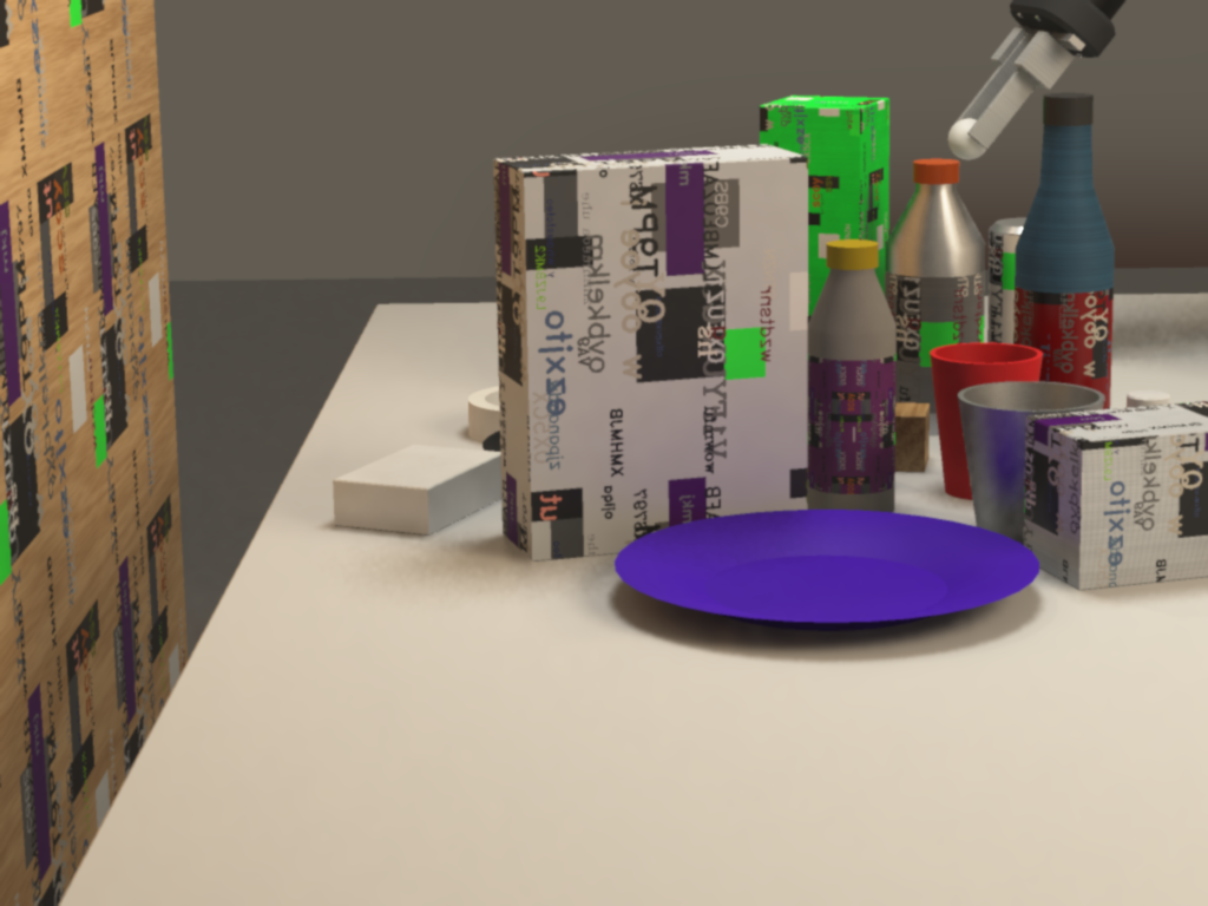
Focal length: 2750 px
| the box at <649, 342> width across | 17 centimetres |
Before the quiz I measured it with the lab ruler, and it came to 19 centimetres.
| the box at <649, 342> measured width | 19 centimetres |
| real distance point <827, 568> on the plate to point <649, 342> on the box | 17 centimetres |
